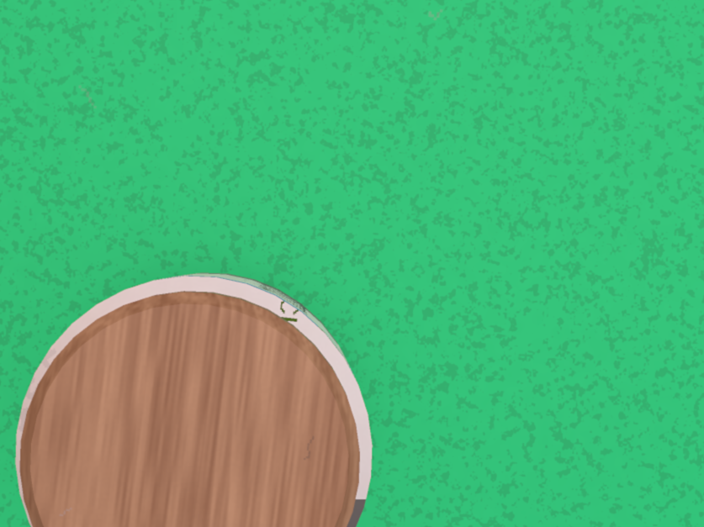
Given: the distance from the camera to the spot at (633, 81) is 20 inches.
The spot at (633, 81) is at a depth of 20 inches.
